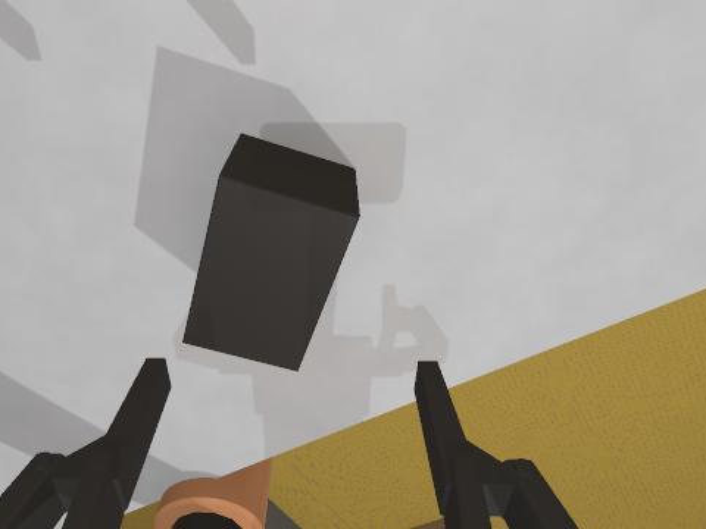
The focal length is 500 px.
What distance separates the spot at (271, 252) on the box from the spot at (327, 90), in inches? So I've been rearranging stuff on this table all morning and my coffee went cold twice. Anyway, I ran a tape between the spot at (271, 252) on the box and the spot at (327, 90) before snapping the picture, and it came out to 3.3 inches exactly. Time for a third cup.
3.3
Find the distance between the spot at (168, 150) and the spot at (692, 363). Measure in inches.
54.9
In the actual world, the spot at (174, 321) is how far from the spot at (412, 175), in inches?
6.8
